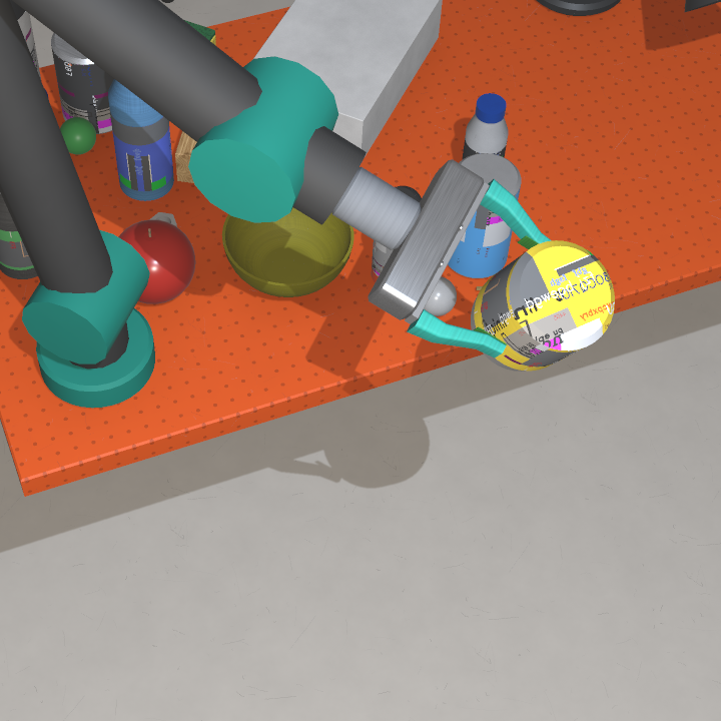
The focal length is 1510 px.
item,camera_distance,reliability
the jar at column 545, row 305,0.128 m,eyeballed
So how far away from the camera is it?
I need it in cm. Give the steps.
Actual size ≈ 9.9 cm
Endpoints: (489, 333), (607, 272)
Apparent size = √((607 − 489)² + (333 − 272)²) = 133 px
Distance = focal length × actual size / apparent size = 1510 × 9.9 / 133 = 112.4 cm
